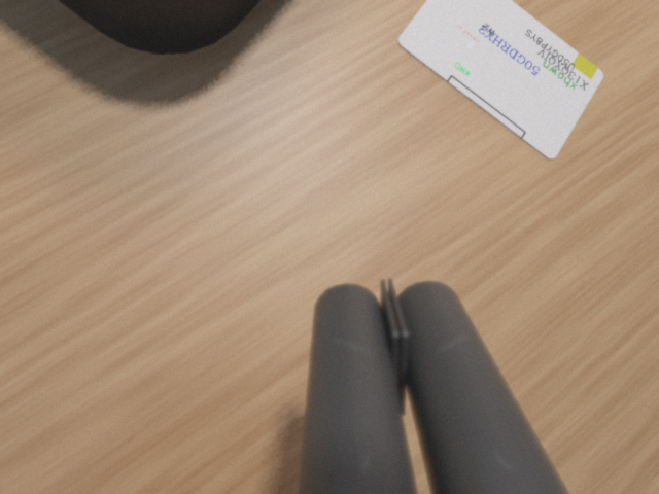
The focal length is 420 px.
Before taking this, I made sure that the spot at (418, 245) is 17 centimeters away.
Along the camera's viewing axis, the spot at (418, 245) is 17 centimeters out.
